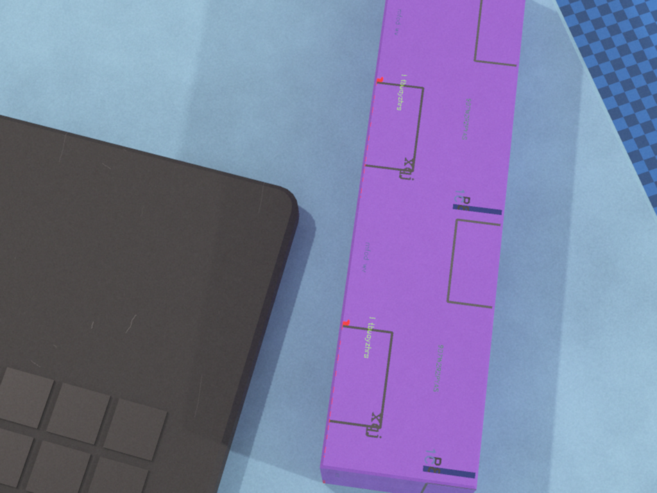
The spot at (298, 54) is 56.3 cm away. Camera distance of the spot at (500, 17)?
50.7 cm
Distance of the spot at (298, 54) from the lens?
56.3 cm
